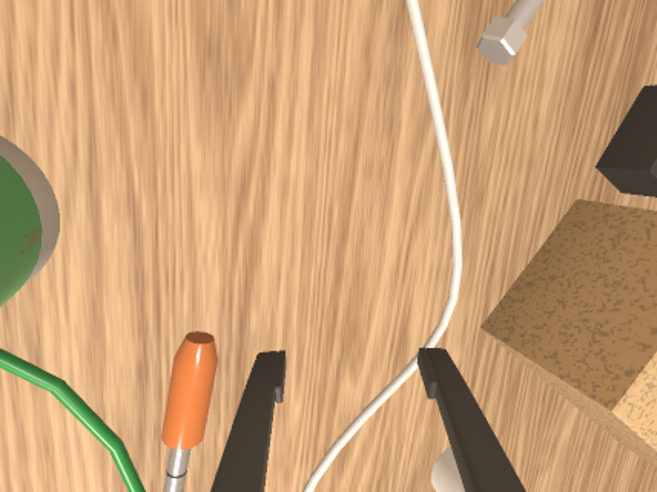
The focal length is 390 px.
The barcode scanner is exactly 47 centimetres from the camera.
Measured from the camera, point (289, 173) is 12.5 centimetres away.
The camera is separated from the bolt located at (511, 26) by 12.4 centimetres.
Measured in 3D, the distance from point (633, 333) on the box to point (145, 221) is 15.3 centimetres.
